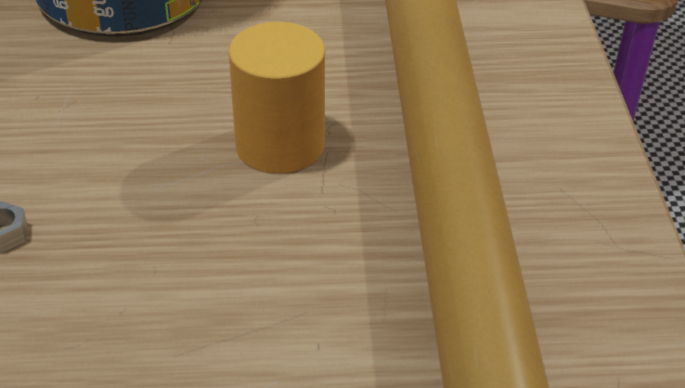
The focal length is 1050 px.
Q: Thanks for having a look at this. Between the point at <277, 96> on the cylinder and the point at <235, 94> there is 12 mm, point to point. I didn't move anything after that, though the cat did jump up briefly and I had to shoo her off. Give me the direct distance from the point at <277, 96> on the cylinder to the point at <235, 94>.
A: 12 mm
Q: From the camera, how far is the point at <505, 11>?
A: about 297 mm
